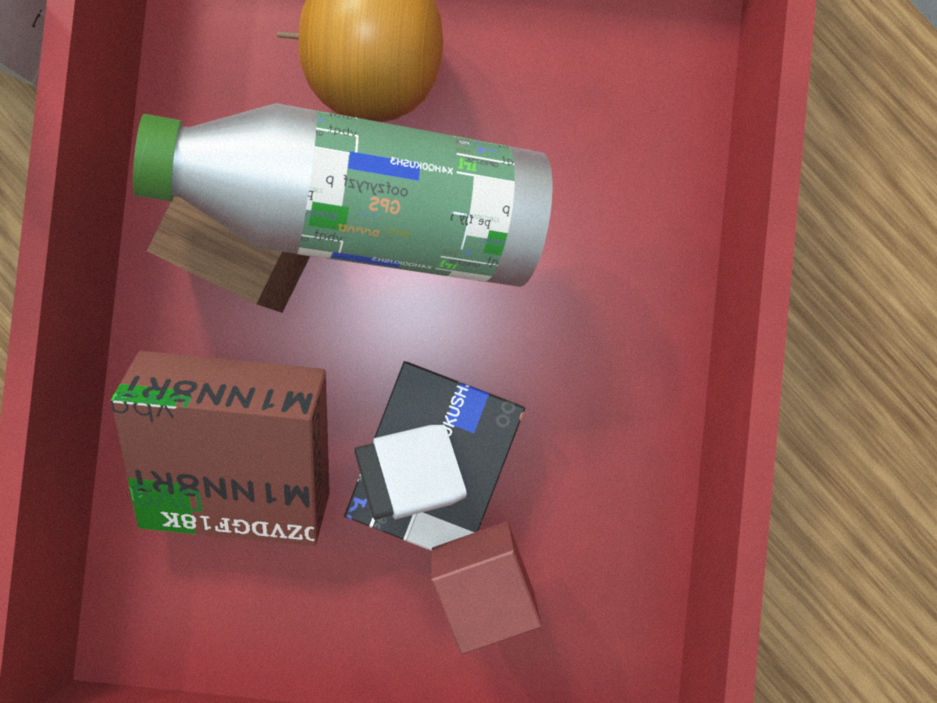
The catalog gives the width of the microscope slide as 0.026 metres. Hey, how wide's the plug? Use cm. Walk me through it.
Distance ≈ 38.9 cm
Edge pixels: (363, 484), (456, 460)
Apparent span = sqrt((456 - 363)^2 + (484 - 460)^2) = 96 px
Focal length ≈ 940 px
Actual span = distance * apparent span / focal length = 38.9 * 96 / 940 = 4.0 cm
